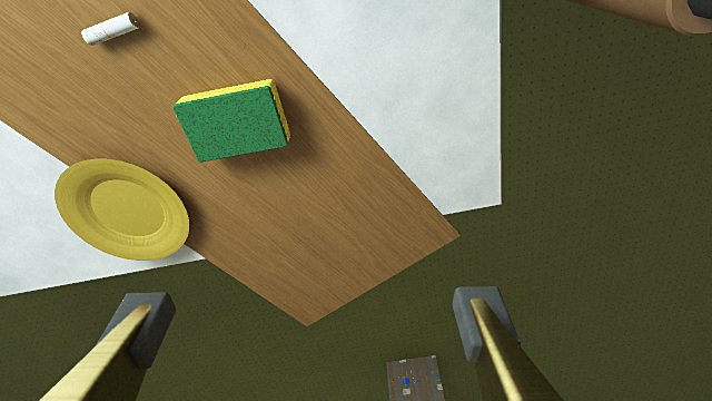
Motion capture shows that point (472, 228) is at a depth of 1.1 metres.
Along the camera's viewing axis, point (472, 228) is 1.1 metres out.
